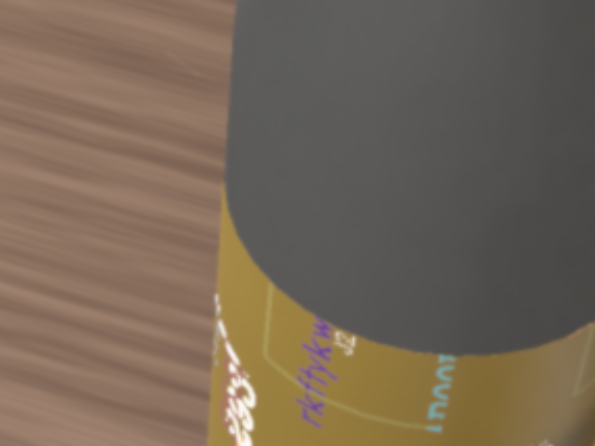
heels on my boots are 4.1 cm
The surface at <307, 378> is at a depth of 36.3 cm.
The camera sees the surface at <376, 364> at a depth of 35.1 cm.
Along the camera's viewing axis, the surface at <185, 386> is 52.8 cm out.
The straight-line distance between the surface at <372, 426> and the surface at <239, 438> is 3.9 cm.
